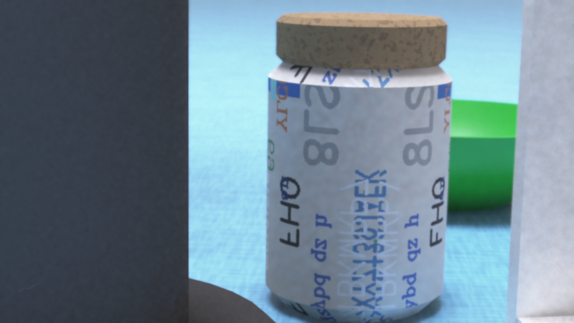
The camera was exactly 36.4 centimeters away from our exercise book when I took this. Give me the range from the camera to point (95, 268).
Around 19.4 centimeters.

